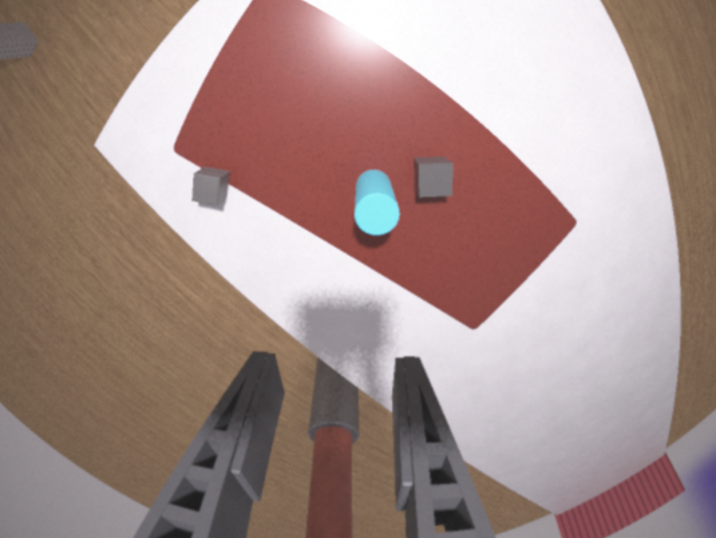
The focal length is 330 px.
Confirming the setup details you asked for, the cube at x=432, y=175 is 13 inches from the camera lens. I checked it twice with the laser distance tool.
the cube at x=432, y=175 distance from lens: 13 inches
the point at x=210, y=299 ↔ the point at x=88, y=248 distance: 26.3 inches
